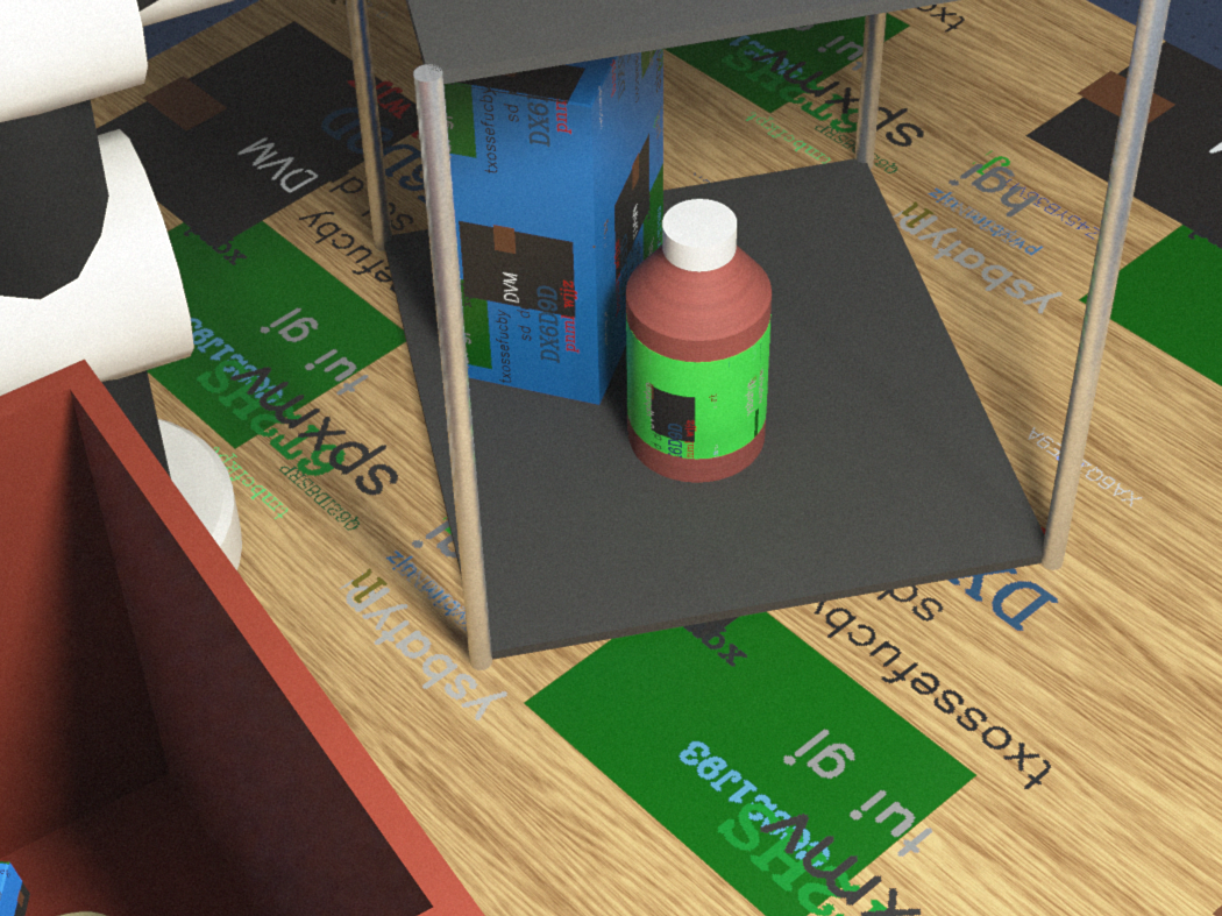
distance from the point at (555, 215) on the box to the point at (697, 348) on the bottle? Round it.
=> approx. 8 centimetres
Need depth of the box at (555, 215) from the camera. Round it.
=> approx. 97 centimetres
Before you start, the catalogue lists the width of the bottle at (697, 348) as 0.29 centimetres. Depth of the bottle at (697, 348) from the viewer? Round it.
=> approx. 95 centimetres
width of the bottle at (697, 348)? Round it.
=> It looks closer to 6 centimetres, so I'd double-check that 0.29 centimetres.
